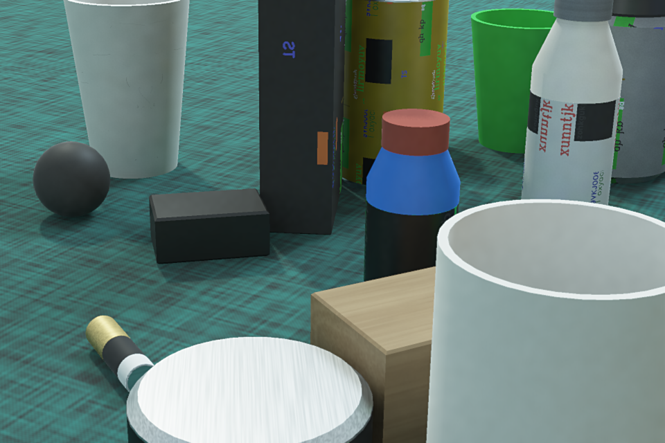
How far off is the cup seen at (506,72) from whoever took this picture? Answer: Approx. 729 mm.
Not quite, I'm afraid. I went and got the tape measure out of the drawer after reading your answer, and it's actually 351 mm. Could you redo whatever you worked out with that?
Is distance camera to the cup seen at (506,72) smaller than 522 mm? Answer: Yep.
